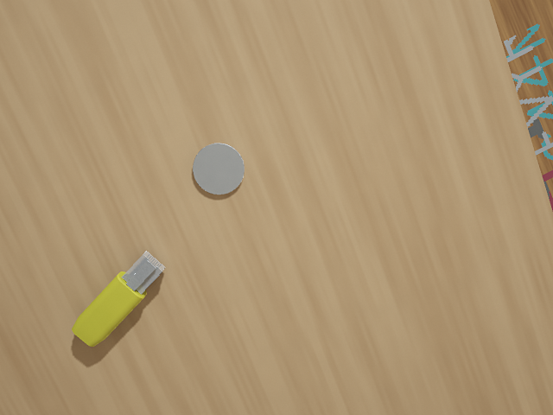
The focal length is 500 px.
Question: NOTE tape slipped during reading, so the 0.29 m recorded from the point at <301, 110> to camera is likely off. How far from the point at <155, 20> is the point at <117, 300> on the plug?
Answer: 0.124 m.

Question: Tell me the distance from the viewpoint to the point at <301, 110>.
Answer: 0.221 m.

